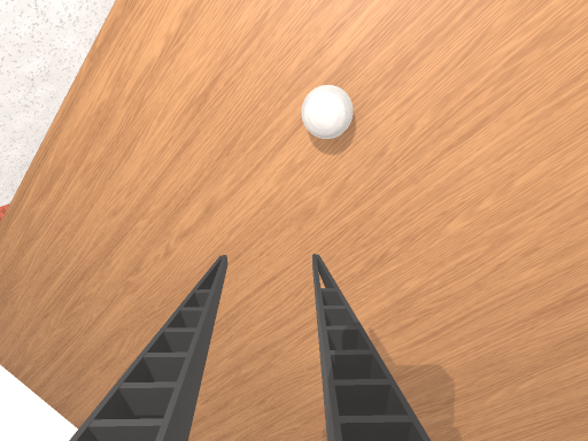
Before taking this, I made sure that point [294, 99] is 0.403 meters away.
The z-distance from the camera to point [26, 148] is 0.908 meters.
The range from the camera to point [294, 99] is 0.403 meters.
